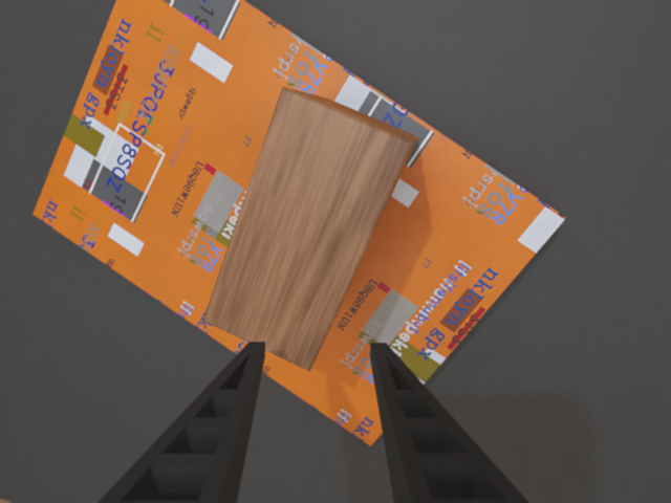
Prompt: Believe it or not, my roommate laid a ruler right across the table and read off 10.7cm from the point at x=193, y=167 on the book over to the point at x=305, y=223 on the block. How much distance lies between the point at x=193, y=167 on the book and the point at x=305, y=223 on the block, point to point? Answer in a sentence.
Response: The Euclidean distance from the point at x=193, y=167 on the book to the point at x=305, y=223 on the block measures 10.7cm.

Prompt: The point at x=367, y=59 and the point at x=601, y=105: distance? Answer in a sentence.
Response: The segment joining the point at x=367, y=59 and the point at x=601, y=105 has a length of 11.2cm.

